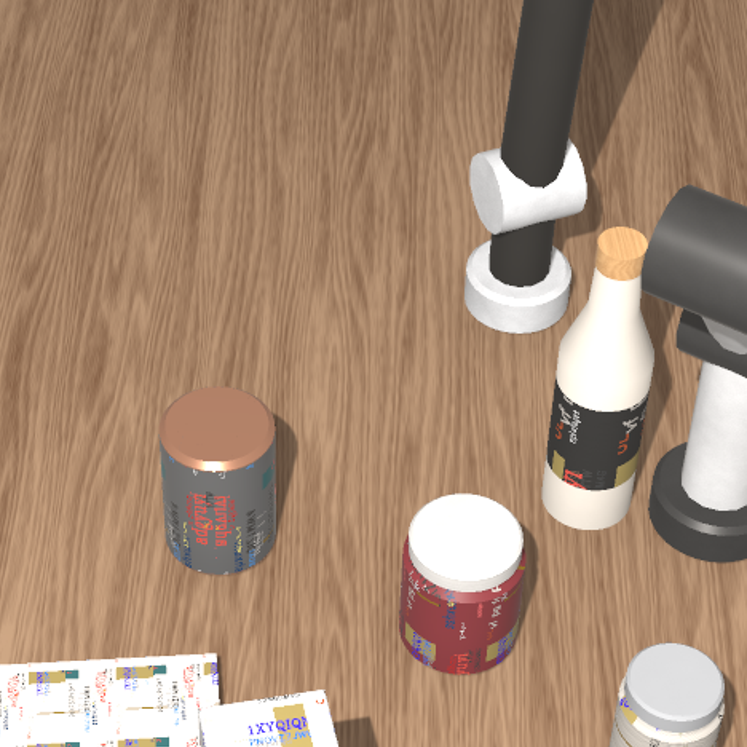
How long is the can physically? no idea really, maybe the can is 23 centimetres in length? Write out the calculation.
Depth ≈ 142.7 cm
Opposite edges: (217, 387), (217, 573)
Size in the image = 573 - 387 = 186 px
Focal length ≈ 2200 px
Actual size = depth · size in the image / focal length = 142.7 · 186 / 2200 = 12.1 cm
